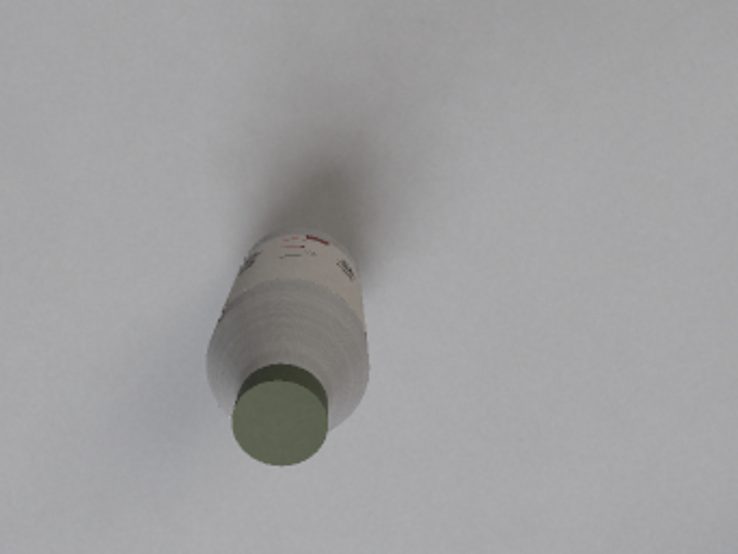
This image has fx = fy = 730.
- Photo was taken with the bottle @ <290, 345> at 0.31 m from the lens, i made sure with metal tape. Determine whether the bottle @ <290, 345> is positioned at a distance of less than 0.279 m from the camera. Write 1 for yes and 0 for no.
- 0
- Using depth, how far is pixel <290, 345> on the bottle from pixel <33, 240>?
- 0.227 m
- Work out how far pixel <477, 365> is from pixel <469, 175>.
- 0.123 m
